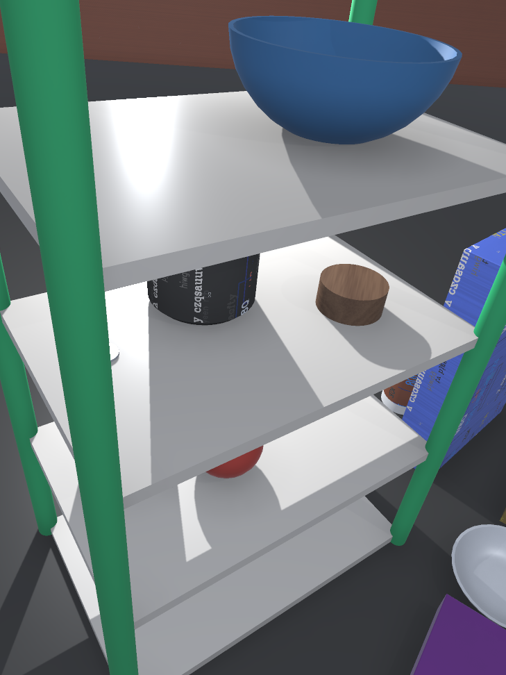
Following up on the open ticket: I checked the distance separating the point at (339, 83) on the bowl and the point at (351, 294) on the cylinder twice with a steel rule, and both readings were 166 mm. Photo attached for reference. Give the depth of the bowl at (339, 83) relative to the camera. 286 mm
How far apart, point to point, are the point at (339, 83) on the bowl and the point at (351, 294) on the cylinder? 166 mm
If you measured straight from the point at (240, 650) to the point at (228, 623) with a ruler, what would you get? 25 mm
